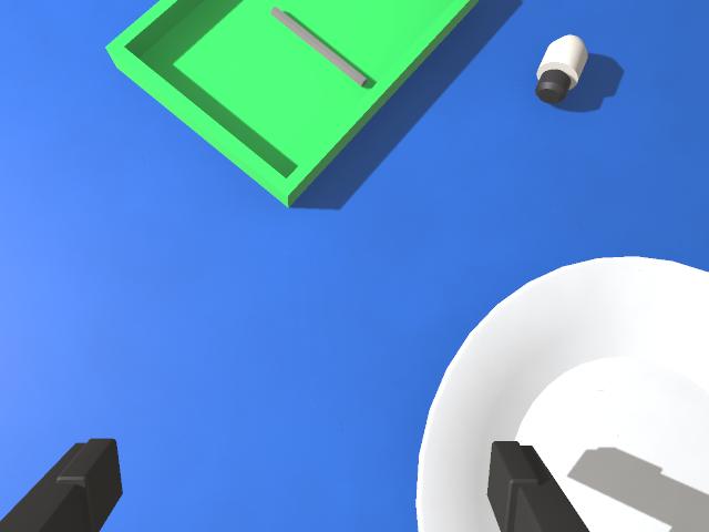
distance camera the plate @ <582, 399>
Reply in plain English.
Its depth is about 259 millimeters.

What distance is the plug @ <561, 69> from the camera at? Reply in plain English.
Looks like 286 millimeters.

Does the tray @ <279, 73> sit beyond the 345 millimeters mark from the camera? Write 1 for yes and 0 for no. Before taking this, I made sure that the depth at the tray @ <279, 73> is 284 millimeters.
0

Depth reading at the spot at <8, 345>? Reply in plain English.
240 millimeters.

